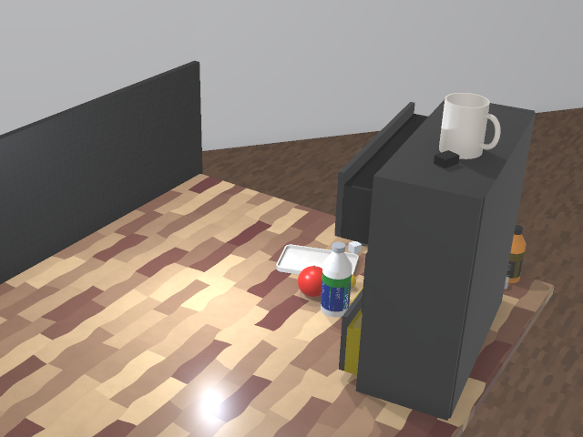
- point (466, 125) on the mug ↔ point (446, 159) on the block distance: 8 cm.
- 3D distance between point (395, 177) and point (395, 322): 30 cm.
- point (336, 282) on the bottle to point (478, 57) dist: 397 cm.
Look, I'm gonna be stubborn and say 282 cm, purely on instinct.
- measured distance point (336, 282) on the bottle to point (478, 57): 397 cm.
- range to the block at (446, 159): 148 cm.
